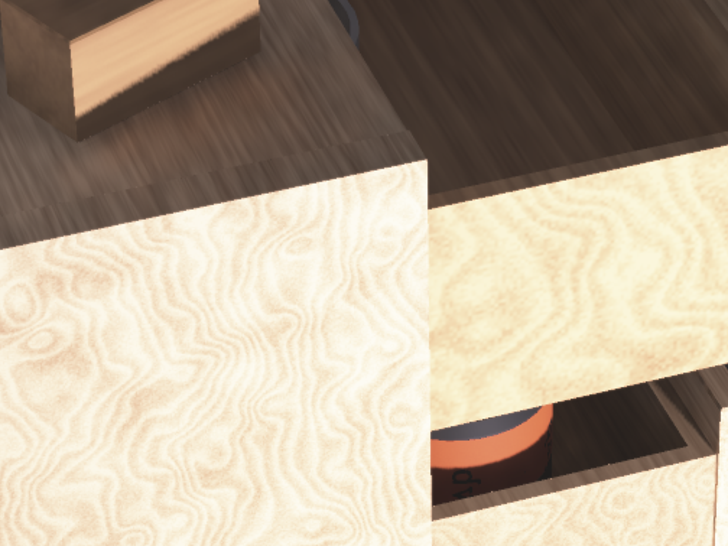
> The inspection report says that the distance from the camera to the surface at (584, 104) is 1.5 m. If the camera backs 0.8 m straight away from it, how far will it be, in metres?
2.3 m
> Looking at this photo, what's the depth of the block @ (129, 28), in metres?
1.3 m
